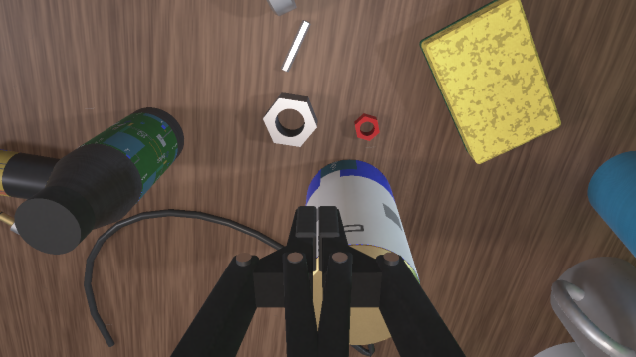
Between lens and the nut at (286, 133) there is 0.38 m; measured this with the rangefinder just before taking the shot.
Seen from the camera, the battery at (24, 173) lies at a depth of 0.38 m.
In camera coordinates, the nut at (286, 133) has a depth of 0.38 m.
